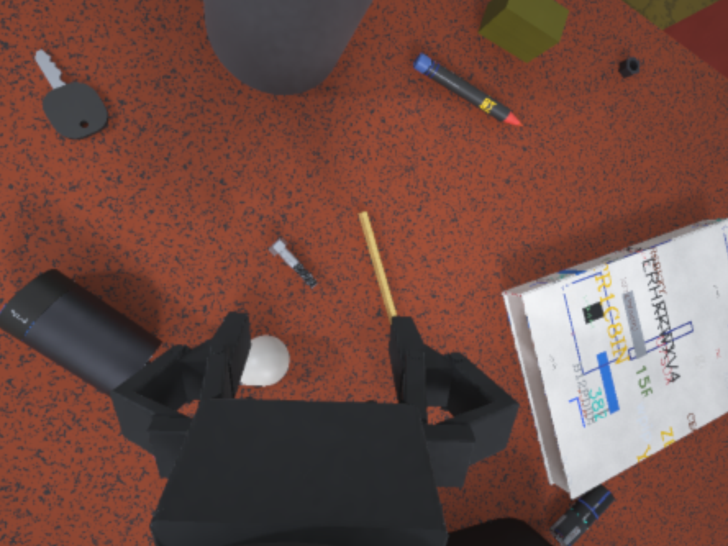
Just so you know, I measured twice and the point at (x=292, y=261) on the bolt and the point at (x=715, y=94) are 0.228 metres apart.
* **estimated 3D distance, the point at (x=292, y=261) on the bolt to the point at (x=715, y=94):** 0.228 metres
